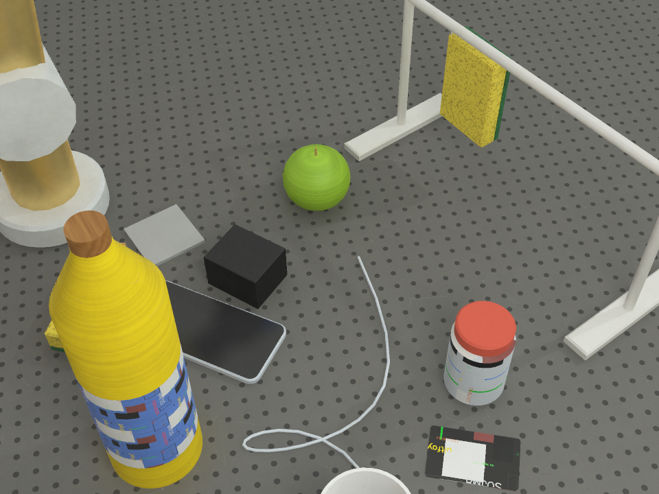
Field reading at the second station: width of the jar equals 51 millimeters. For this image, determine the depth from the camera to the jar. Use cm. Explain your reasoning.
Actual size ≈ 5.1 cm, as given
Edge pixels: (448, 345), (510, 360)
Apparent size = √((510 - 448)² + (360 - 345)²) = 64 px
Focal length ≈ 890 px
Depth = focal length · actual size / apparent size = 890 · 5.1 / 64 = 70.9 cm
